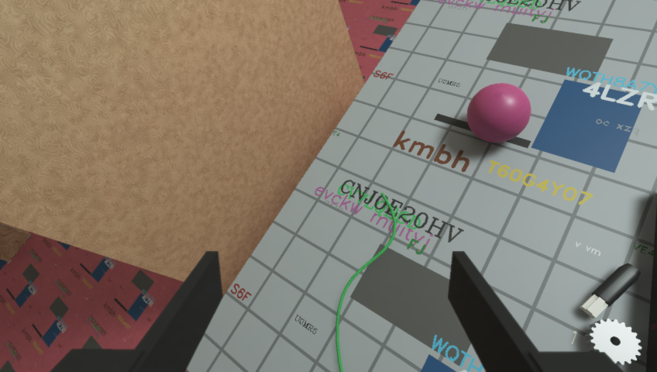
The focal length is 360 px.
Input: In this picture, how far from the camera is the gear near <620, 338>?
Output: 10.8 in
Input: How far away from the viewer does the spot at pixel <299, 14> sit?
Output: 31.5 in
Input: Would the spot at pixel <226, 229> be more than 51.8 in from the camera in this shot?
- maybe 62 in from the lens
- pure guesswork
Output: no
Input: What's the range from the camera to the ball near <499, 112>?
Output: 13.5 in
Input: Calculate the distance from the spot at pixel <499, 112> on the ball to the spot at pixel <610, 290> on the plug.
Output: 6.9 in
